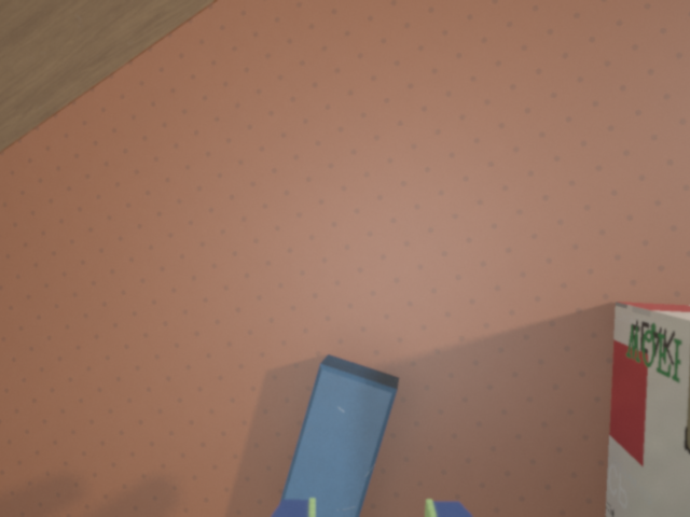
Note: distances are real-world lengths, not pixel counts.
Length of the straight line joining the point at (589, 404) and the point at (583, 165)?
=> The straight-line distance between the point at (589, 404) and the point at (583, 165) is 7 centimeters.
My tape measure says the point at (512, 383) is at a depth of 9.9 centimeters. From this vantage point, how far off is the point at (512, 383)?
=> The camera sees the point at (512, 383) at a depth of 9.9 centimeters.
